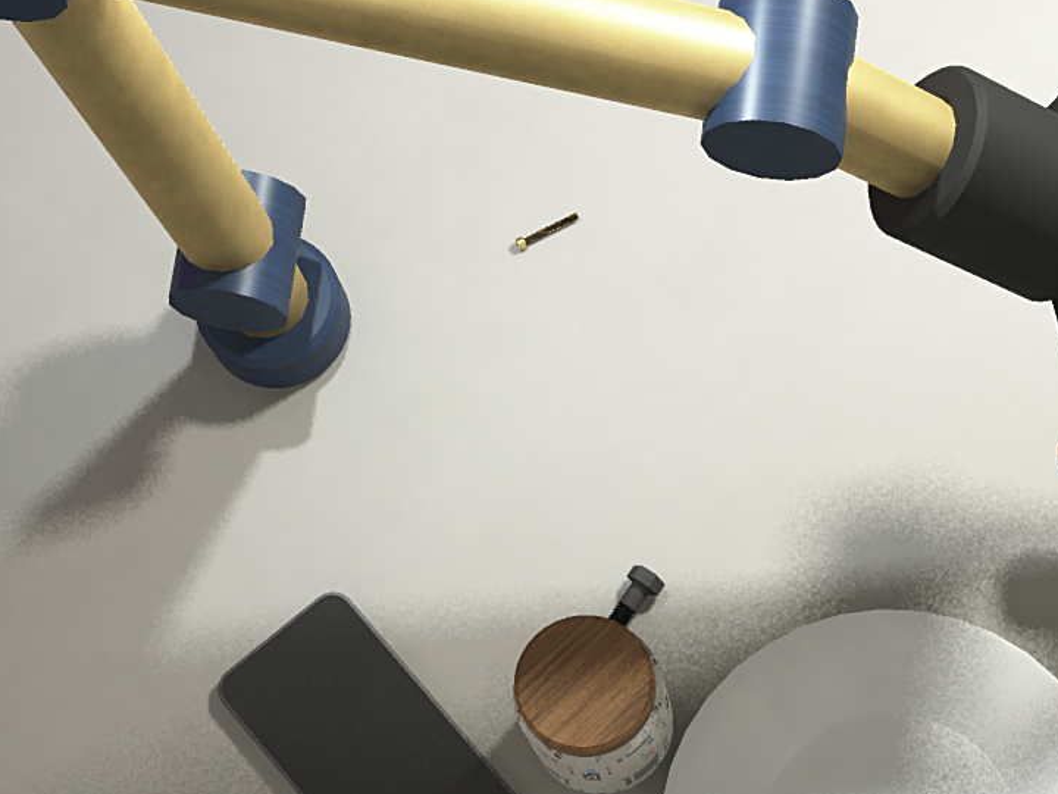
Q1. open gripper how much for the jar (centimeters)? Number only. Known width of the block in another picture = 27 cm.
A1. 6.5

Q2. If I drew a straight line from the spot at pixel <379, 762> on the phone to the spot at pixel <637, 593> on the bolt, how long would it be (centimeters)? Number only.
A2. 14.4

